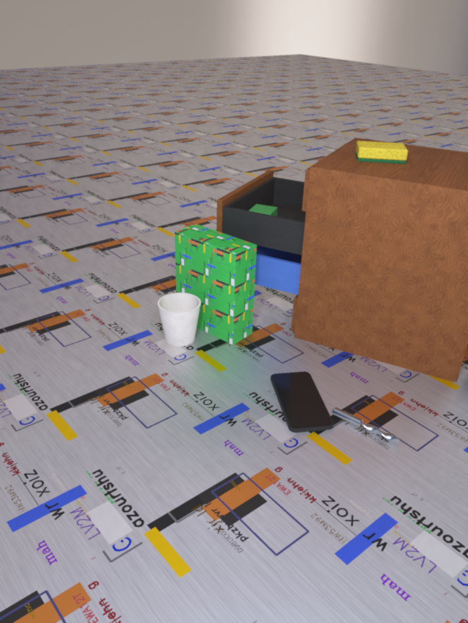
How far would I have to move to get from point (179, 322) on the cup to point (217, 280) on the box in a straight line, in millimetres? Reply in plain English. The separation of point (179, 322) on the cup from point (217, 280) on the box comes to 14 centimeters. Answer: Straight line: 140 mm.
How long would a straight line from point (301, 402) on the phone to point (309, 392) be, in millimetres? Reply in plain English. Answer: It comes to 44 mm.
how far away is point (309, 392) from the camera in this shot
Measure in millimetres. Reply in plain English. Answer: It's 1273 mm away.
